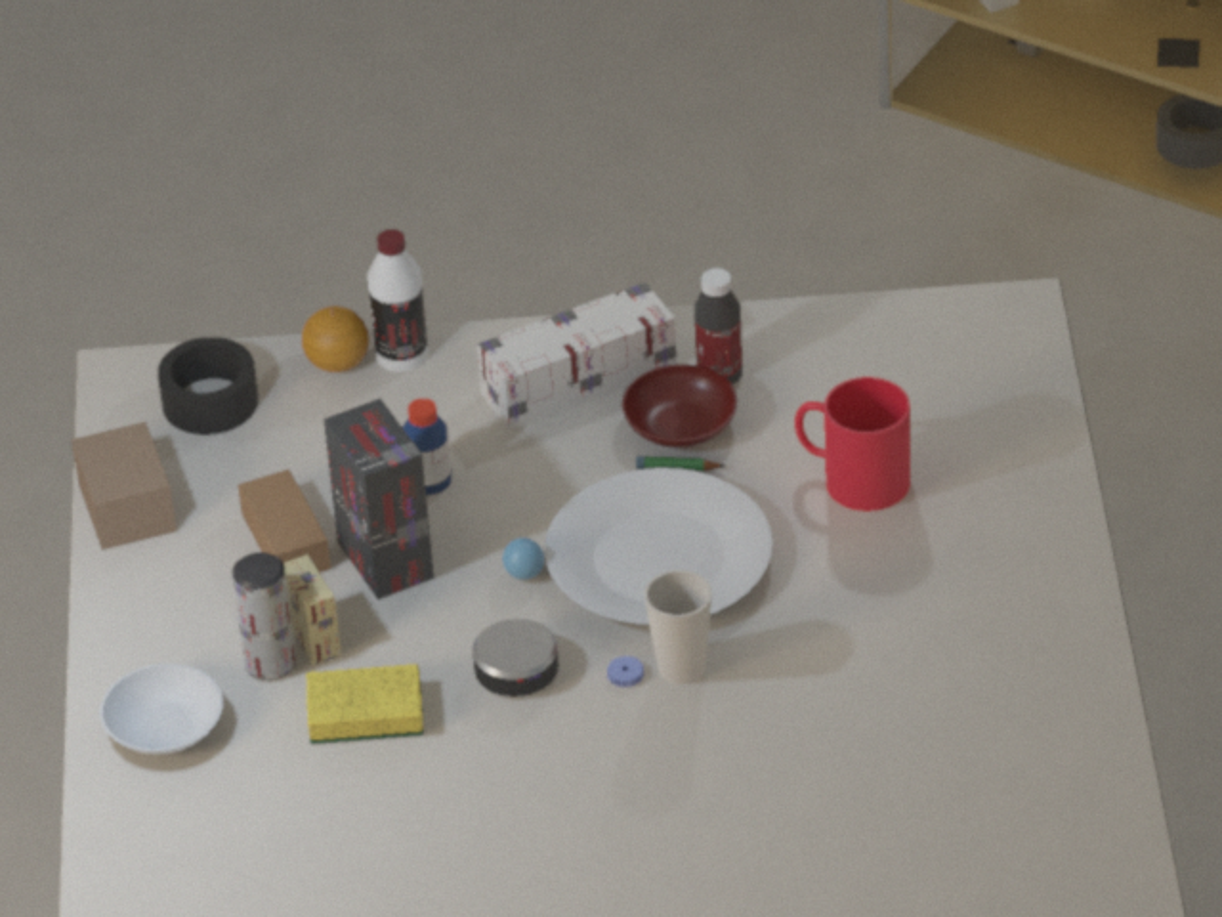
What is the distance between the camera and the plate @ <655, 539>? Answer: 502 centimetres
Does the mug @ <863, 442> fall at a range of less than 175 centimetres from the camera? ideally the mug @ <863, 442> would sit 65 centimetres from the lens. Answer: no
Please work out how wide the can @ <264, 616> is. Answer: 5 centimetres
